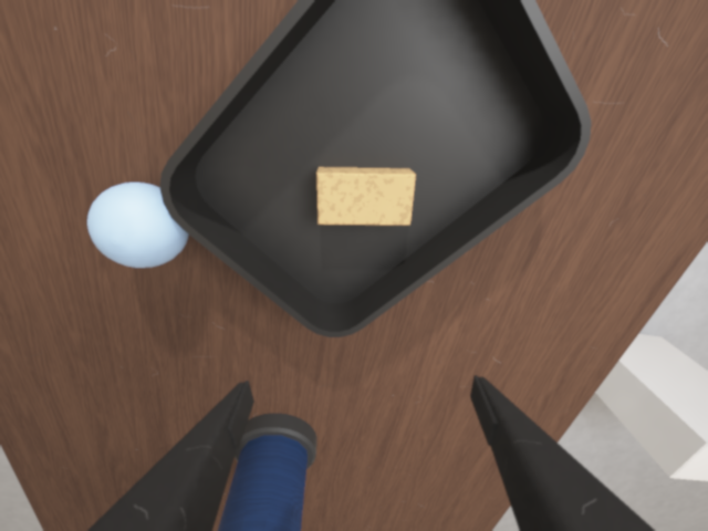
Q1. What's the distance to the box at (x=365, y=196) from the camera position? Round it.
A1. 8 inches

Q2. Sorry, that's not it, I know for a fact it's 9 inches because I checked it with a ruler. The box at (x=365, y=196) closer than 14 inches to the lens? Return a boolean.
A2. True

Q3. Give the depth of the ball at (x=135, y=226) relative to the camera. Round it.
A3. 8 inches

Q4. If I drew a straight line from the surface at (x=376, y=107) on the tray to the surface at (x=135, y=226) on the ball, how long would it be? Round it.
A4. 7 inches

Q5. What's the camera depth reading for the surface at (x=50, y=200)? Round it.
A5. 10 inches

